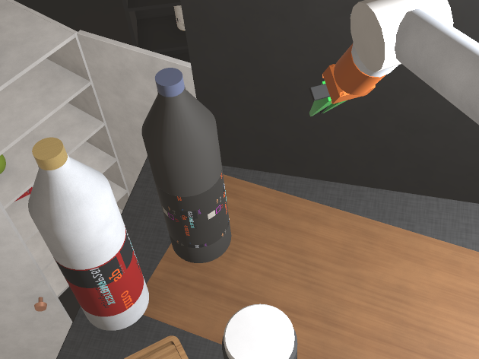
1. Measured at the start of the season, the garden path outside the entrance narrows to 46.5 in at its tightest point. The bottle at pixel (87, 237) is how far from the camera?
26.4 in
